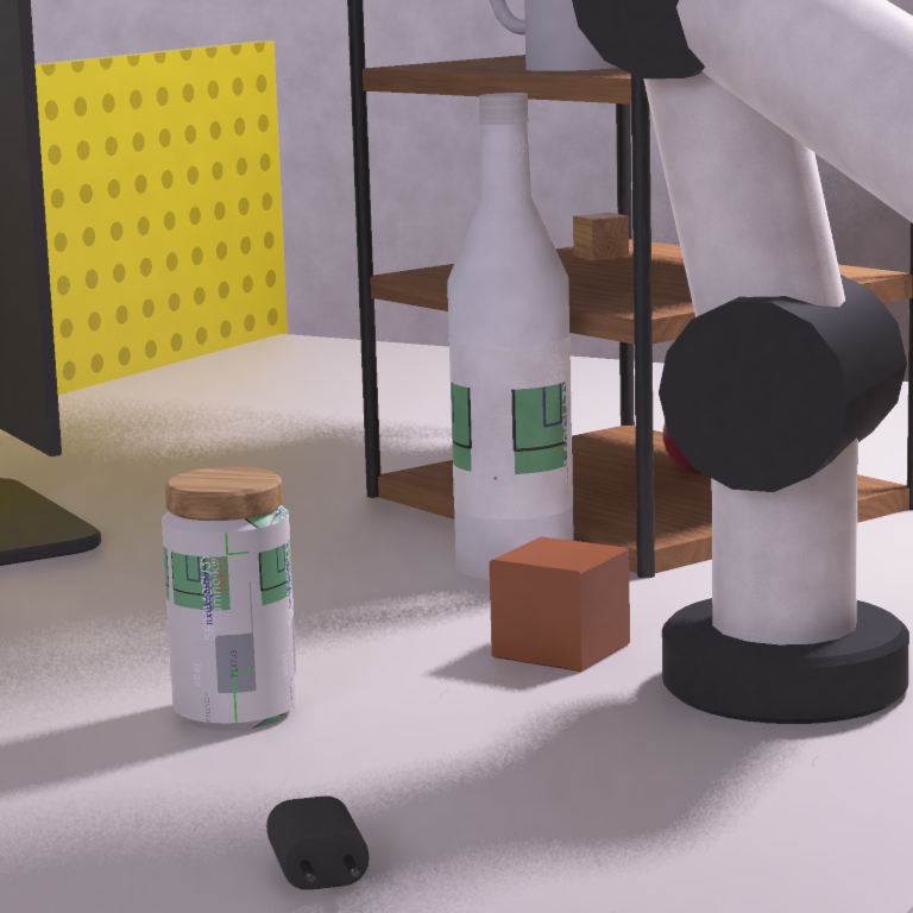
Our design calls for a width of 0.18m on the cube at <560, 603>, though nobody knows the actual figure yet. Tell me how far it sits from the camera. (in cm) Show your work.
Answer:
True size ≈ 8.0 cm
Opposite edges: (490, 603), (629, 603)
Size in pixels = 629 - 490 = 139 px
Focal length ≈ 2290 px
Distance = focal length * true size / size in pixels = 2290 * 8.0 / 139 = 131.8 cm
